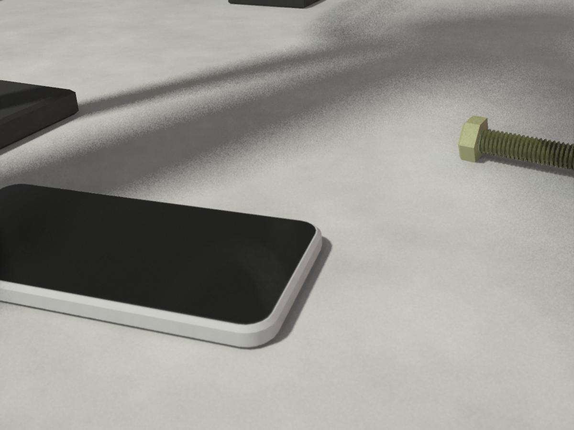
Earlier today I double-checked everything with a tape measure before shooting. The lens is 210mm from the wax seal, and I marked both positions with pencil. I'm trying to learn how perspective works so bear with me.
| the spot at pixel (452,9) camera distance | 612mm |
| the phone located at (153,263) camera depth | 221mm |
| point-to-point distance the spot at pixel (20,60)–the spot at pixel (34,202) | 270mm |
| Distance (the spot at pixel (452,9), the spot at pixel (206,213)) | 449mm |
